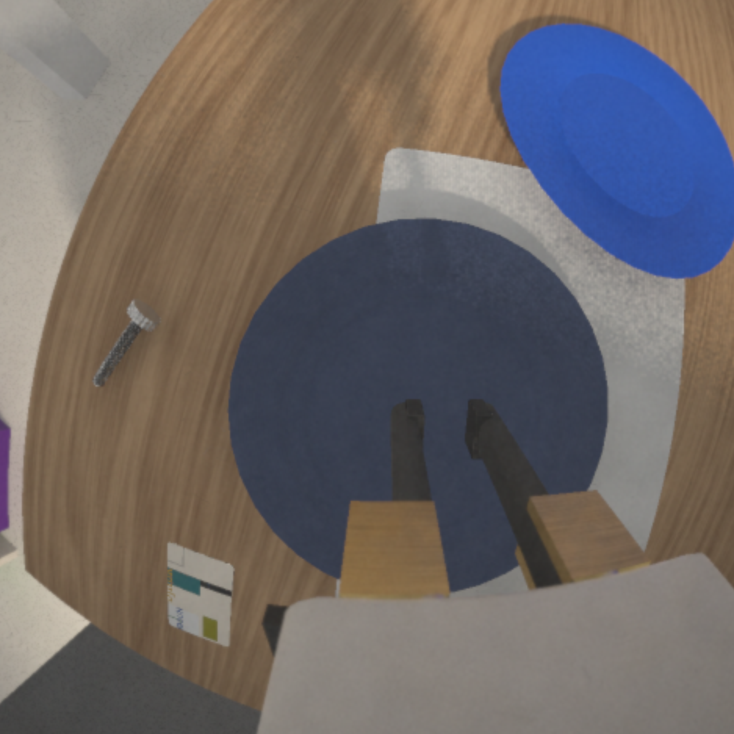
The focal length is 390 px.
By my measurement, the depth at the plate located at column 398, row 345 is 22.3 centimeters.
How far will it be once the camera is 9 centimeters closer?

That comes to 13.3 centimeters.

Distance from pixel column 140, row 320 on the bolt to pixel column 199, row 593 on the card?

Measured point to point, pixel column 199, row 593 on the card and pixel column 140, row 320 on the bolt are 20.1 centimeters apart.

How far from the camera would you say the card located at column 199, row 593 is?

Measured from the camera, the card located at column 199, row 593 is 23.8 centimeters away.

